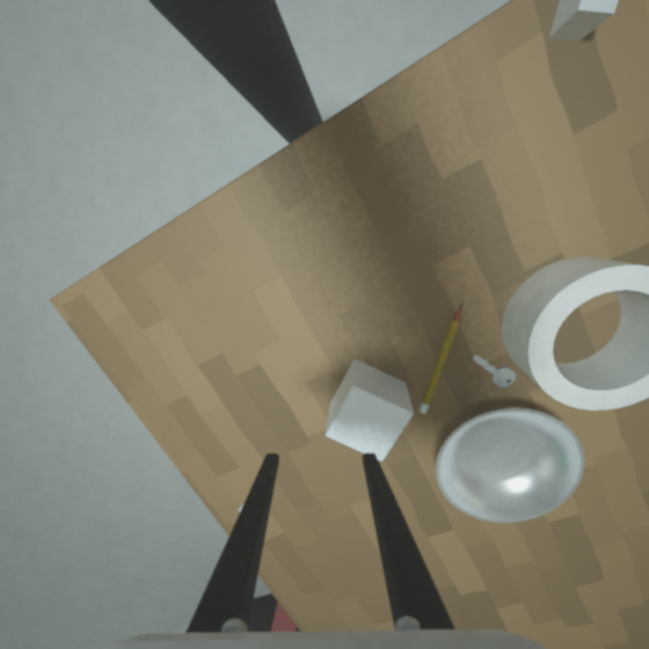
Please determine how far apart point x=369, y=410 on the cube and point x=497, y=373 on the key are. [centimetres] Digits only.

12.6

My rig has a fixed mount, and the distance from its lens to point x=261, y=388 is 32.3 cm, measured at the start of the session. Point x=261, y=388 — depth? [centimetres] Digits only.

32.3

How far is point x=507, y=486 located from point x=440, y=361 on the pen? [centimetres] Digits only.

14.9

